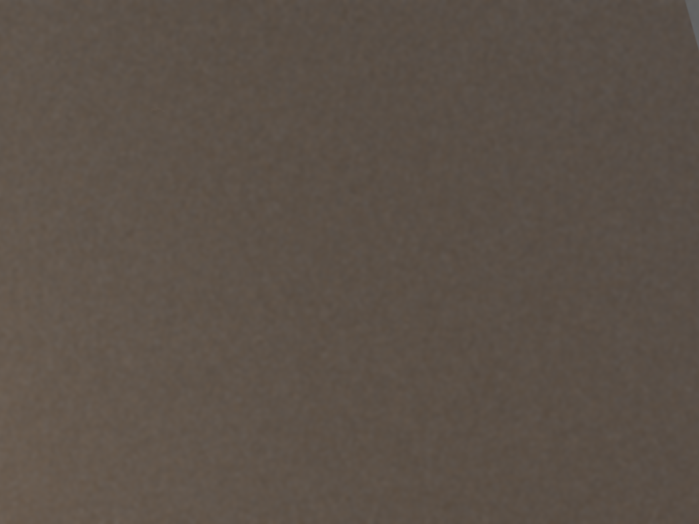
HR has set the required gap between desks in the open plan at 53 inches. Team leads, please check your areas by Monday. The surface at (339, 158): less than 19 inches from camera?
Yes
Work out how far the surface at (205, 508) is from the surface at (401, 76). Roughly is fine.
Around 7 inches
